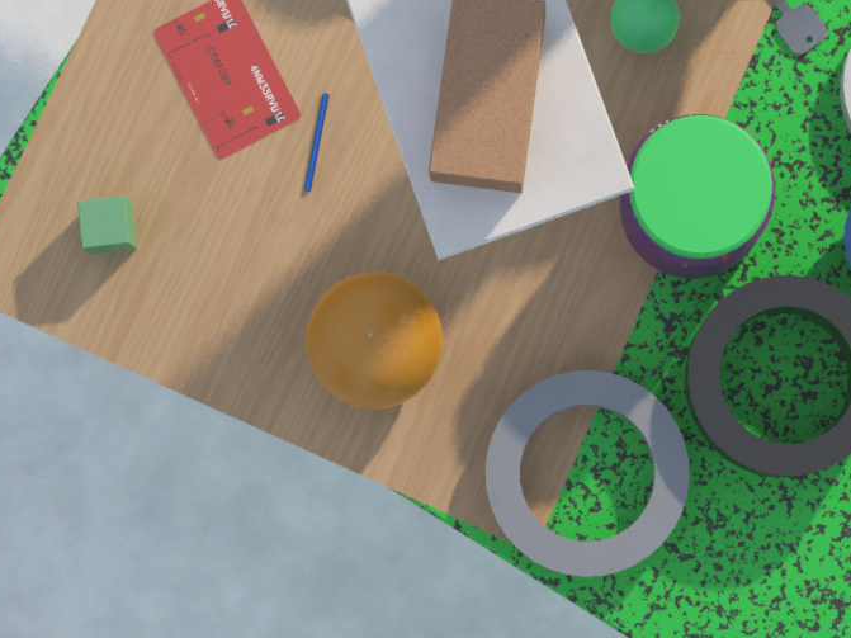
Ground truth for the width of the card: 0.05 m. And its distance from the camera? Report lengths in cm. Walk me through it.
True size ≈ 5.0 cm (your figure)
Edge pixels: (186, 95), (268, 52)
Size in pixels = √((268 - 186)² + (95 - 52)²) = 93 px
Focal length ≈ 3090 px
Distance = focal length × true size / size in pixels = 3090 × 5.0 / 93 = 166.1 cm
